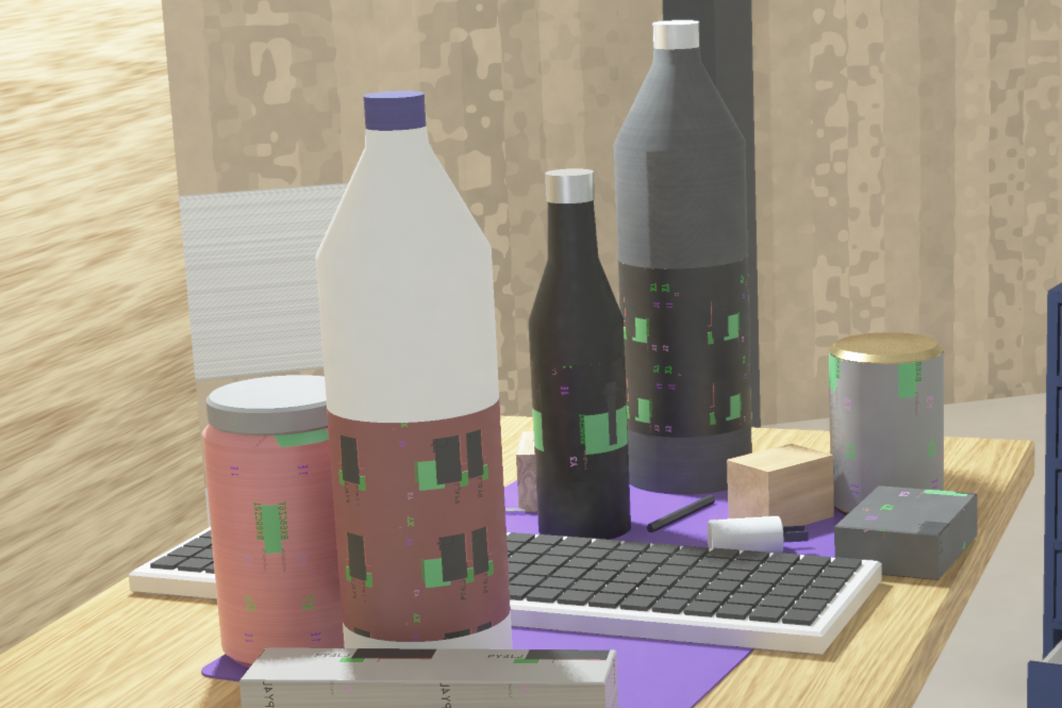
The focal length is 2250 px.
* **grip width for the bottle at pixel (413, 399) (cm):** 8.6
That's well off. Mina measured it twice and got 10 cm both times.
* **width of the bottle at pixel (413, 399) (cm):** 10
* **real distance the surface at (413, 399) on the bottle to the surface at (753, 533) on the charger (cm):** 38.8
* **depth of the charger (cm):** 160.9
